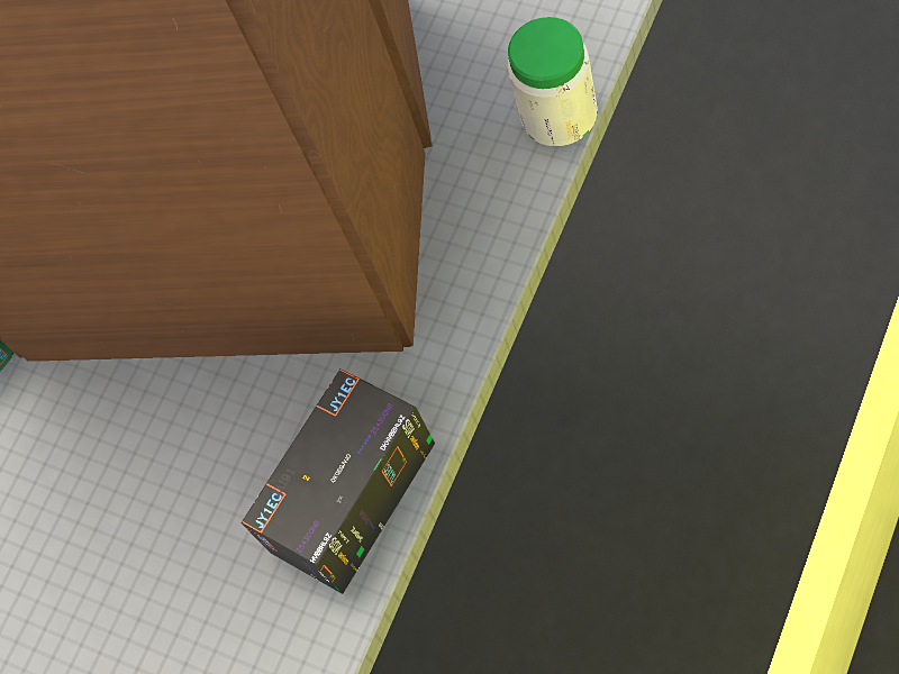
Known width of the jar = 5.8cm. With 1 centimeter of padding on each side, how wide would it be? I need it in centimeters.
Going by the figure you gave, it's 7.8 centimeters.
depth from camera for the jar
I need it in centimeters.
The camera is 113.4 centimeters from the jar.
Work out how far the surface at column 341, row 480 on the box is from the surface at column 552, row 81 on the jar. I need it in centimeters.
It comes to 33 centimeters.
